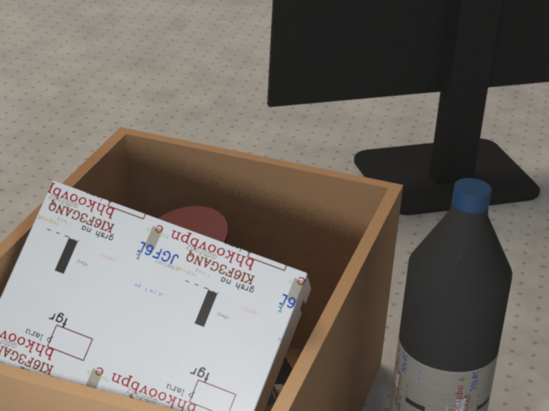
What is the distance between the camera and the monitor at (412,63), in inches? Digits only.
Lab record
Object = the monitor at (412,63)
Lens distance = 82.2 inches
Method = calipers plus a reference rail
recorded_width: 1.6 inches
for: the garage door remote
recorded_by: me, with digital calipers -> 82.2
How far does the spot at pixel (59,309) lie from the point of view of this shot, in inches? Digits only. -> 50.5
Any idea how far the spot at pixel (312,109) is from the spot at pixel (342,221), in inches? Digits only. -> 34.5
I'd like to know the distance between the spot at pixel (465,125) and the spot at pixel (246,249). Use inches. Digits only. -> 24.6
